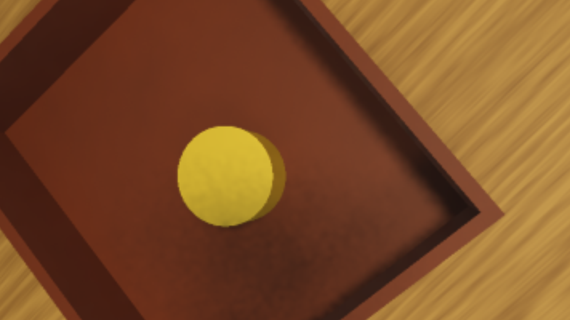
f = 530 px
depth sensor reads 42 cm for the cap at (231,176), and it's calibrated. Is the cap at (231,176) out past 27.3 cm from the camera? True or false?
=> True
